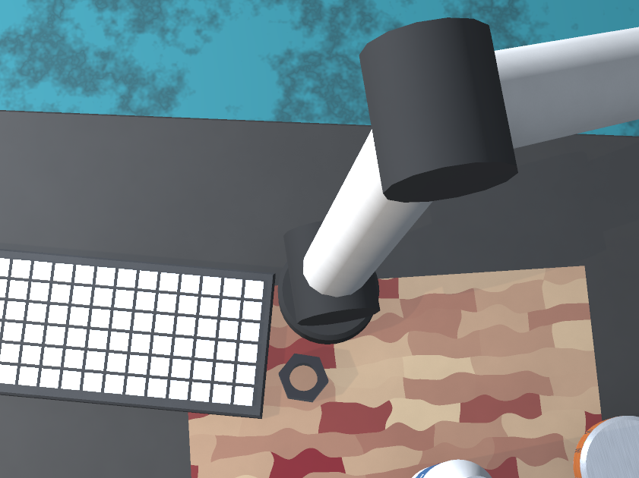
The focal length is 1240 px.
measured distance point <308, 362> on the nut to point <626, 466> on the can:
0.284 meters
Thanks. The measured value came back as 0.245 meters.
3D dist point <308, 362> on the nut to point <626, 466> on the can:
0.245 meters
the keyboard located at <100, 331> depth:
0.937 meters
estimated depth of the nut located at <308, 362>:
0.933 meters
